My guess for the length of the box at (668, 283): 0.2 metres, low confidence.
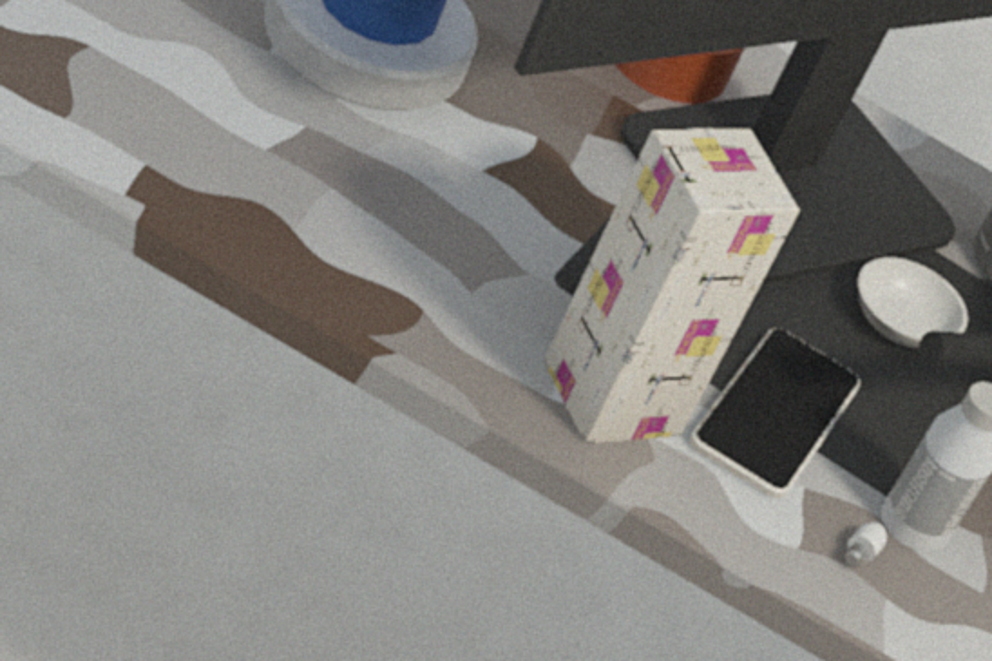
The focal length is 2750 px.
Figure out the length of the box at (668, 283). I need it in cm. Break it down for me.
Distance ≈ 167.0 cm
Opposite edges: (598, 440), (743, 130)
Apparent size = √((743 - 598)² + (440 - 130)²) = 342 px
True size = distance · apparent size / focal length = 167.0 · 342 / 2750 = 20.8 cm
